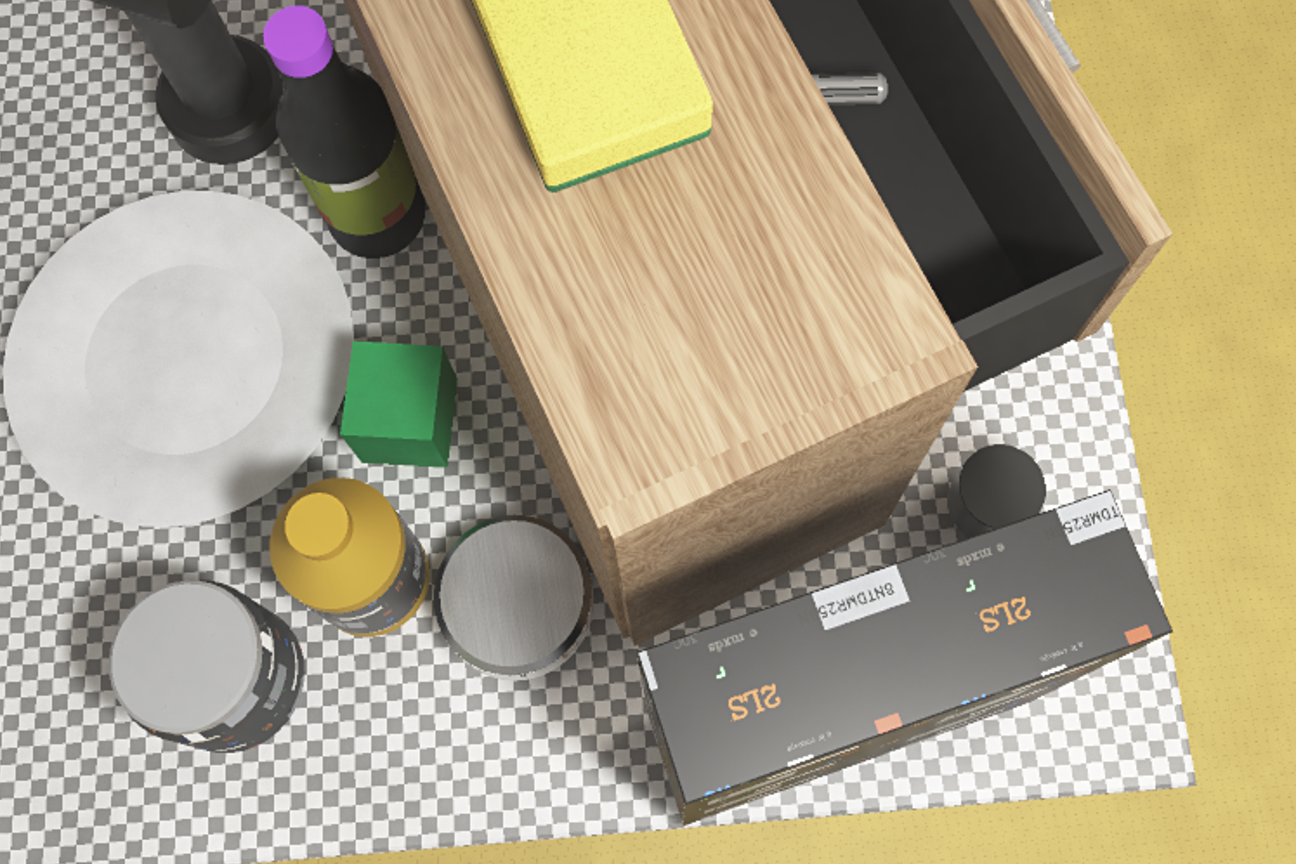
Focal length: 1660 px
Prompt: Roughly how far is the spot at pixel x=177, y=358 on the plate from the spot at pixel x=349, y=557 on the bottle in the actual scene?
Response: 228 millimetres

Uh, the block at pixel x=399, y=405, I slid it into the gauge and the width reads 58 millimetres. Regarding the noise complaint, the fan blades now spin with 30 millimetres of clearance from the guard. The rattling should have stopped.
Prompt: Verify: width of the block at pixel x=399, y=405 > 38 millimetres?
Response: yep

